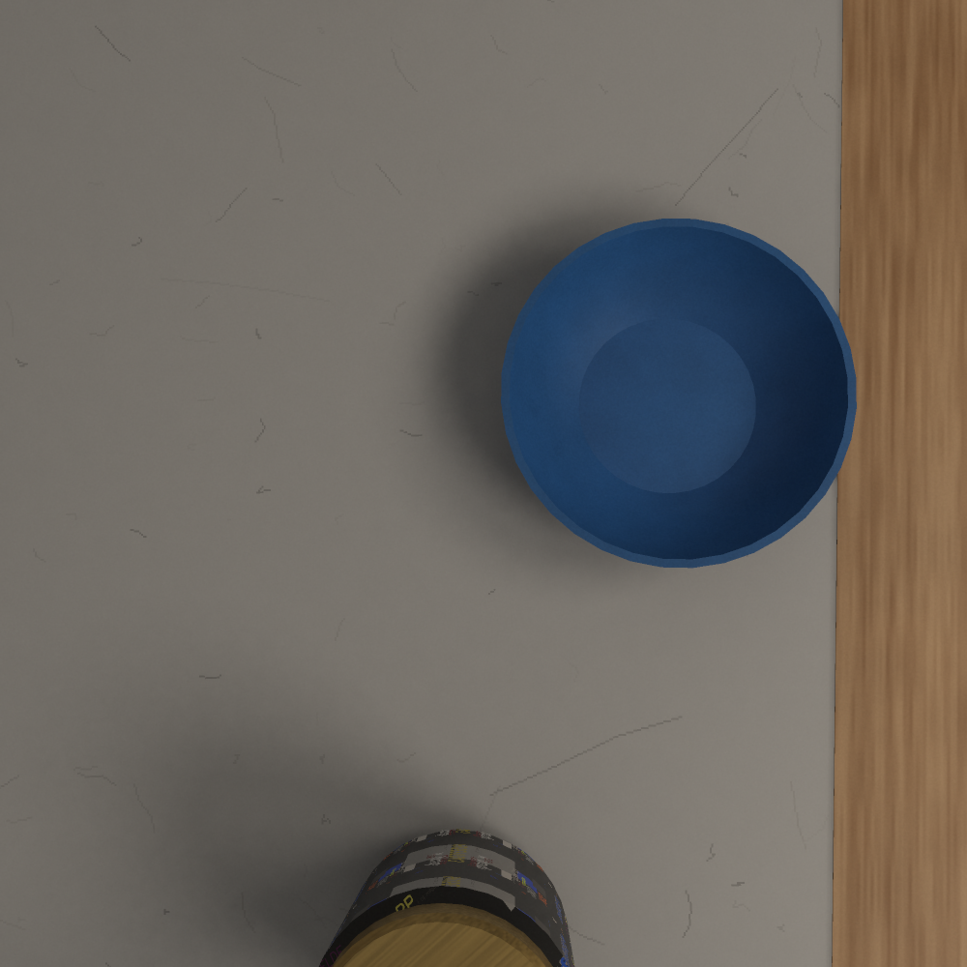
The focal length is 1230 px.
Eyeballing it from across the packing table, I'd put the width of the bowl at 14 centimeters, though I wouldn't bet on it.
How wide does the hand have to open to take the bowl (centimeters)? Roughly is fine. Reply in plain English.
Something like 12 centimeters.

